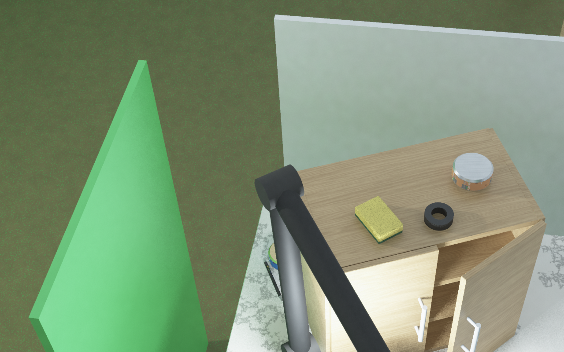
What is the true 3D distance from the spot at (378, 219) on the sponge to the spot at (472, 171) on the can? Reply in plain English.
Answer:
In the real scene, the spot at (378, 219) on the sponge and the spot at (472, 171) on the can are separated by 0.23 metres, point to point.
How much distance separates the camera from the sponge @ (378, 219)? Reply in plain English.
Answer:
The sponge @ (378, 219) has a depth from the camera of 1.79 metres.
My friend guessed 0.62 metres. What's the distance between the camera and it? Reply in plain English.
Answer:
The z-distance from the camera to the sponge @ (378, 219) is 1.79 metres.
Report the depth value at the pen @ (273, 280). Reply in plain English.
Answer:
The depth of the pen @ (273, 280) is 2.26 metres.
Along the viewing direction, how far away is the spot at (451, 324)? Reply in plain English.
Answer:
The spot at (451, 324) sits 2.14 metres from the camera.
